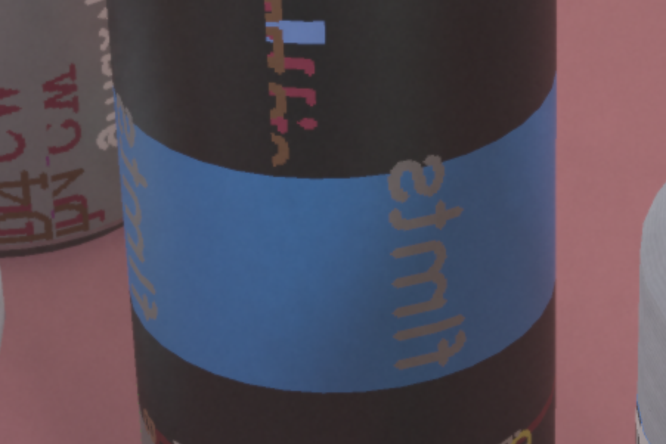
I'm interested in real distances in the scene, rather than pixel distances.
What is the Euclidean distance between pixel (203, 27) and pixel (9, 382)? 13.2cm.
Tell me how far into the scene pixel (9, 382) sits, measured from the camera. 52.6cm.
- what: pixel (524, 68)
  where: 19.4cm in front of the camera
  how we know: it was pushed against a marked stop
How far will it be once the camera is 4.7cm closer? 14.7cm.
